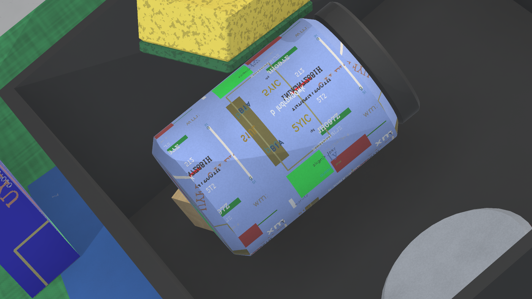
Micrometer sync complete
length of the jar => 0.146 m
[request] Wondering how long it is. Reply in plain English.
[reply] The true length of the jar, not its pixel size, is 0.146 m.
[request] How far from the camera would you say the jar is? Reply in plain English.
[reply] The distance from the camera to the jar is 1.284 m.
